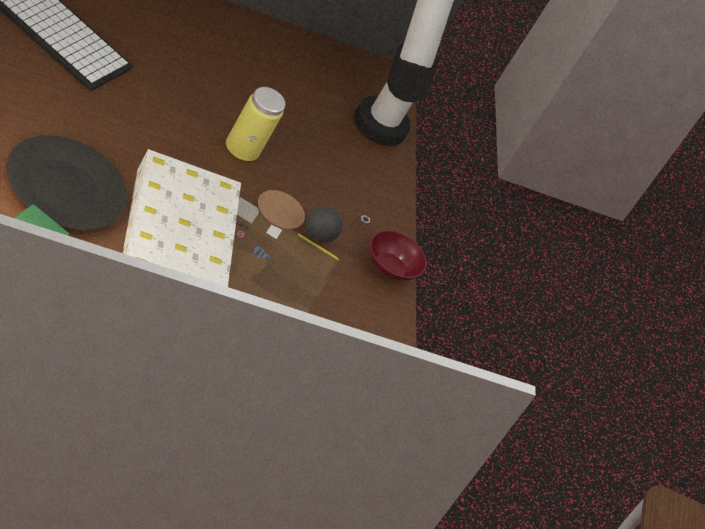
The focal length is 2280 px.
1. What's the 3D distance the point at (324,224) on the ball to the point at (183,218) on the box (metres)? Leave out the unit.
0.3
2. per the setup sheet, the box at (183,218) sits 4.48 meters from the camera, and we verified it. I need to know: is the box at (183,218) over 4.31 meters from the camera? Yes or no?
Yes.
